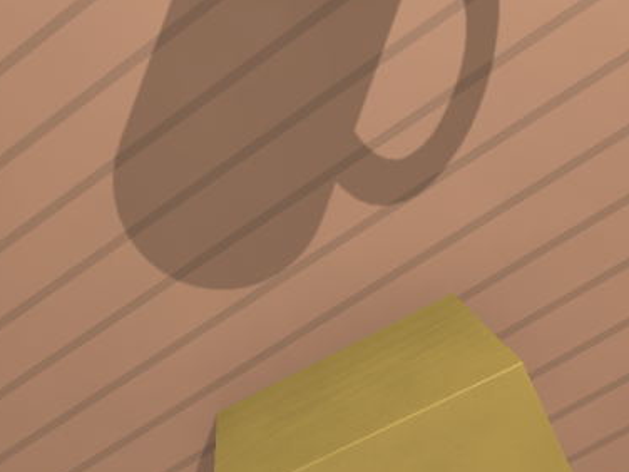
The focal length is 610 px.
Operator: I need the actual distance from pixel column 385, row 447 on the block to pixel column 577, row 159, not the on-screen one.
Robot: 13.2 cm
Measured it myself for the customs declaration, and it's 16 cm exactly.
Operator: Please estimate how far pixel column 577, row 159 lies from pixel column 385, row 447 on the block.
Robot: 16 cm
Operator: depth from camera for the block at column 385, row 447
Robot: 23.4 cm
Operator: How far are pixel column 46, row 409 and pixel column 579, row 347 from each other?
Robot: 27.5 cm
